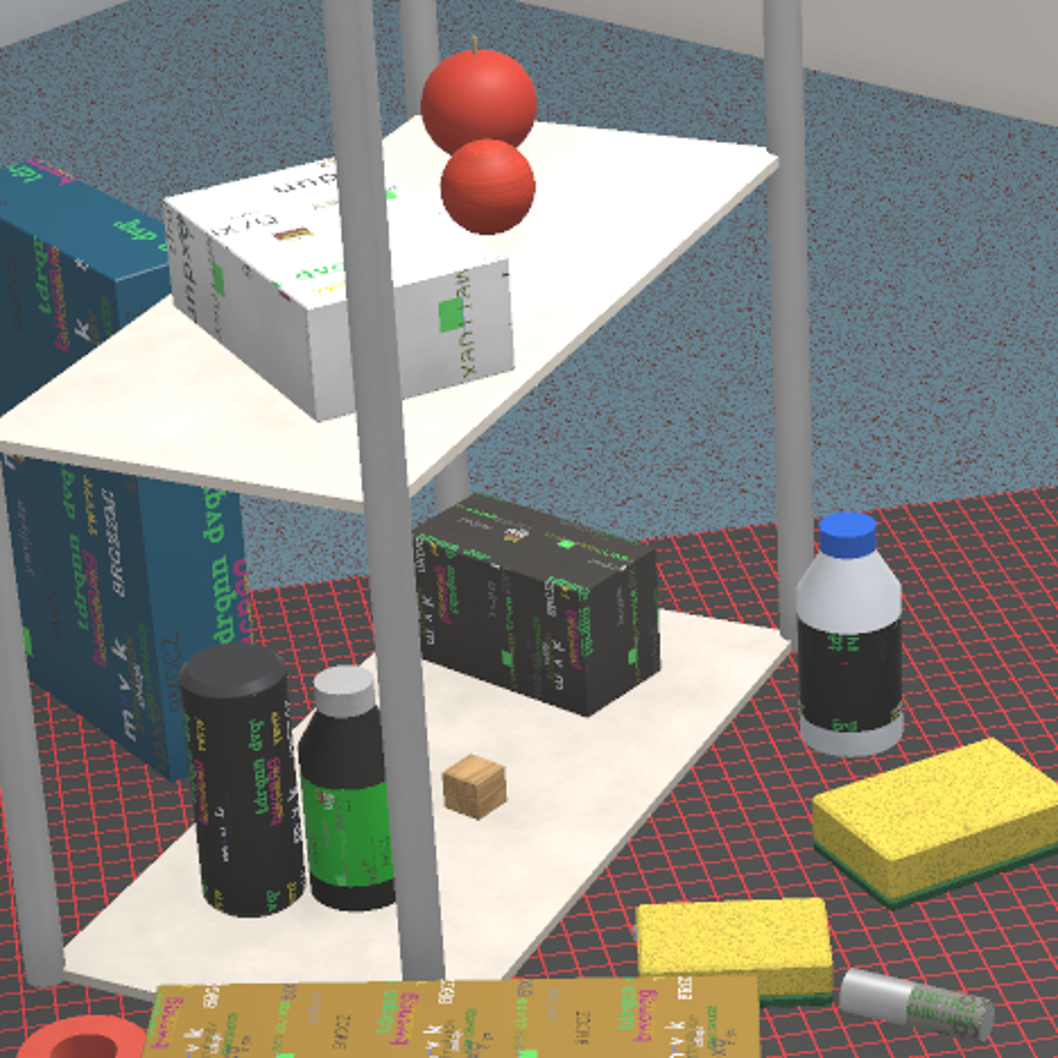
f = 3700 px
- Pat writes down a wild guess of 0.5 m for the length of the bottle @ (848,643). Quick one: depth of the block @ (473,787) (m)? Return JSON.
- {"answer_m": 1.93}
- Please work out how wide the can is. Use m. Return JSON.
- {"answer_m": 0.05}
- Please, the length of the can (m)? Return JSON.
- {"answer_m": 0.14}
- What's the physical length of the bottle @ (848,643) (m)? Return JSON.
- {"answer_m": 0.13}
